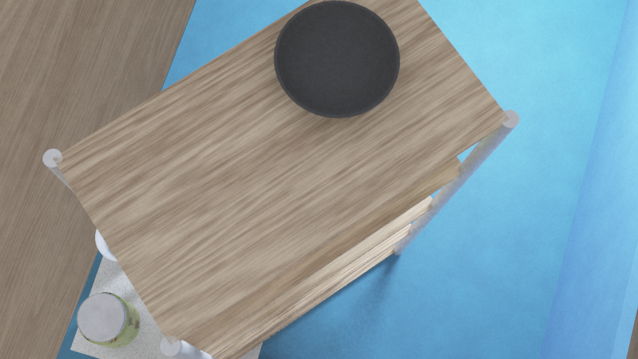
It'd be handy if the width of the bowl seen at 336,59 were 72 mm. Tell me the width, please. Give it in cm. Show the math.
Depth ≈ 74.6 cm
Opposite edges: (273, 59), (399, 59)
Size in pixels = 399 - 273 = 126 px
Focal length ≈ 810 px
Real size = depth × size in pixels / focal length = 74.6 × 126 / 810 = 11.6 cm
